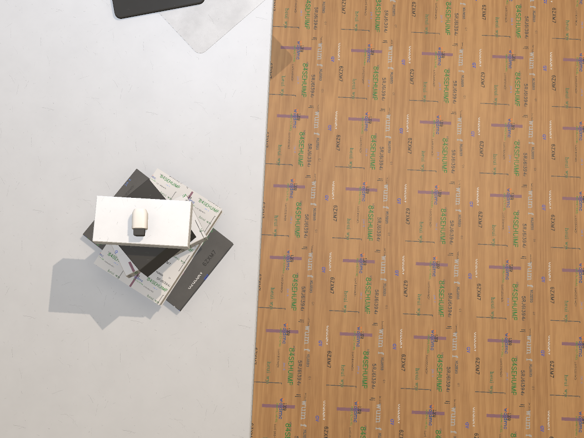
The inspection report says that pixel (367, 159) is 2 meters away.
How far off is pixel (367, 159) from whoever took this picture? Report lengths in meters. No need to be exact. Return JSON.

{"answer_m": 2}

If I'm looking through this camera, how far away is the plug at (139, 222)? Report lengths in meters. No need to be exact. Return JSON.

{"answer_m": 1.2}

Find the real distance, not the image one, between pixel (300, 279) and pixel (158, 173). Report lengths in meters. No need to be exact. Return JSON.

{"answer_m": 0.6}

